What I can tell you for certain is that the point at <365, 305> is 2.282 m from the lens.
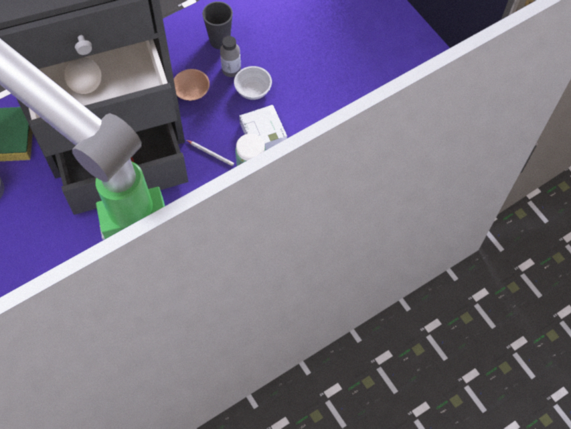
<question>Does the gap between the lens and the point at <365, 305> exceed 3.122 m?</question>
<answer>No.</answer>
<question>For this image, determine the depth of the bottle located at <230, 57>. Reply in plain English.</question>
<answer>The camera is 1.948 m from the bottle located at <230, 57>.</answer>
